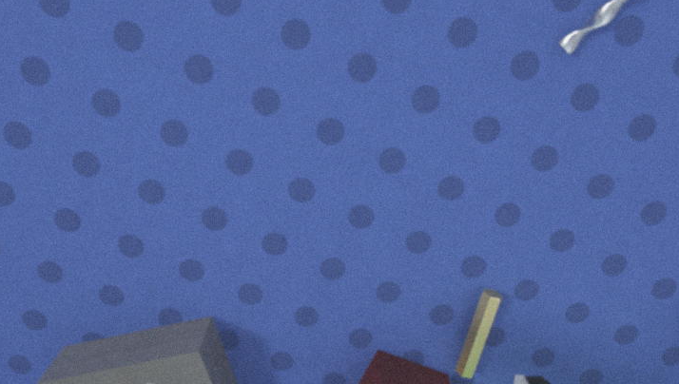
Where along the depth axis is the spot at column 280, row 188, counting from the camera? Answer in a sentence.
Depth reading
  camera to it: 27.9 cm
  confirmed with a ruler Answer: The camera depth at the spot at column 280, row 188 is 27.9 cm.
